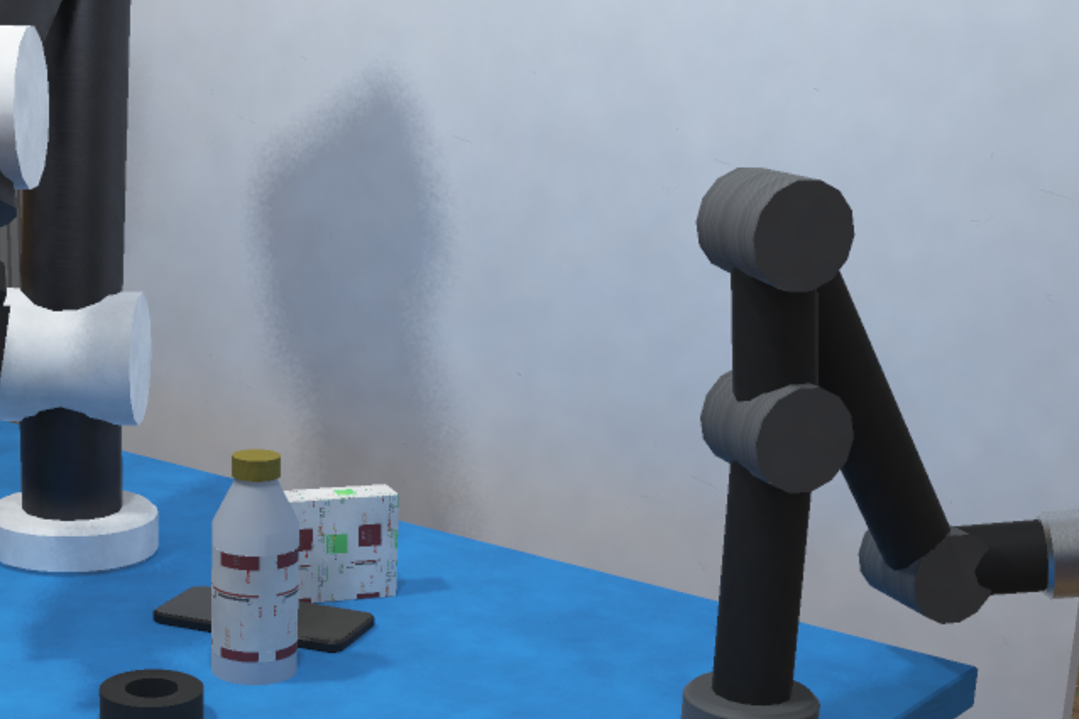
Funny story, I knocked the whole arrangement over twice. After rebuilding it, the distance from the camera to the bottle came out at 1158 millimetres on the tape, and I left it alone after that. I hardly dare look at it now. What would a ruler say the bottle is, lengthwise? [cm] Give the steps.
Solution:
Distance ≈ 115.8 cm (given)
Edge pixels: (255, 450), (255, 684)
Size in pixels = 684 - 450 = 234 px
Focal length ≈ 1880 px
Actual size = distance * size in pixels / focal length = 115.8 * 234 / 1880 = 14.4 cm
